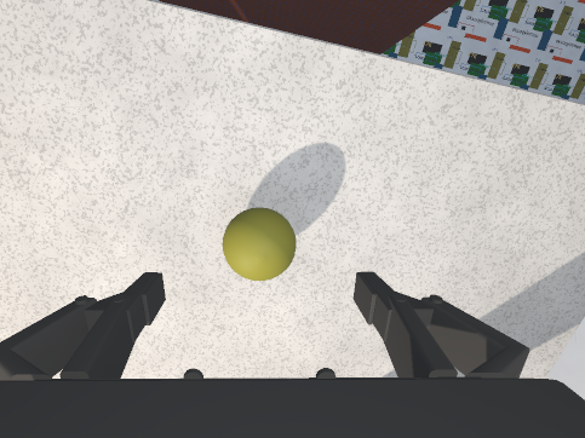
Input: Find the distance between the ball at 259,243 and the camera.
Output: 21.1 cm
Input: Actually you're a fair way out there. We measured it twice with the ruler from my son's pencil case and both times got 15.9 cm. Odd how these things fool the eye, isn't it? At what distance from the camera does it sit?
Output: 15.9 cm
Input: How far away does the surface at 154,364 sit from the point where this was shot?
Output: 22.3 cm
